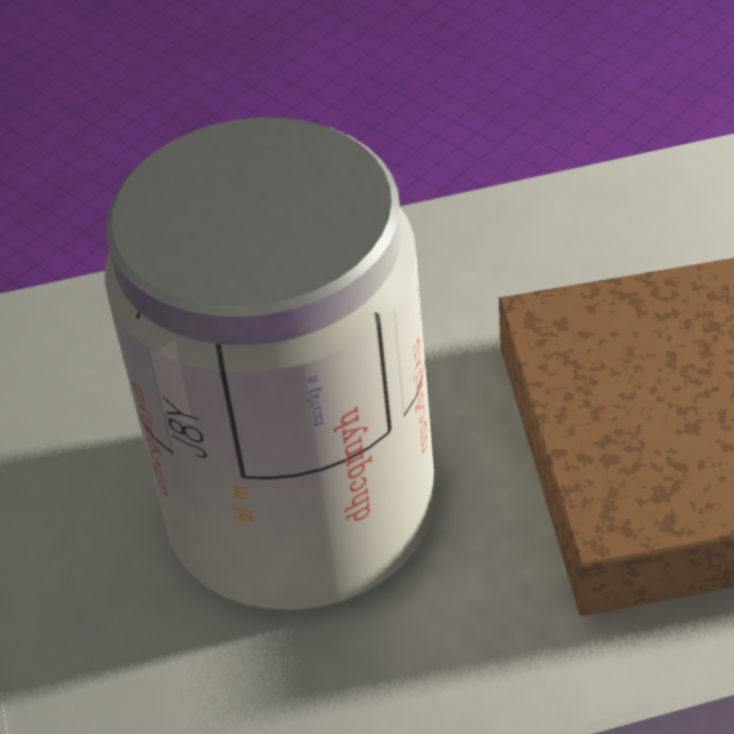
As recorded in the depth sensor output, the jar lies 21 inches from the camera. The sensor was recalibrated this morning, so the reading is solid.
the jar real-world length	6.4 inches
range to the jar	21 inches
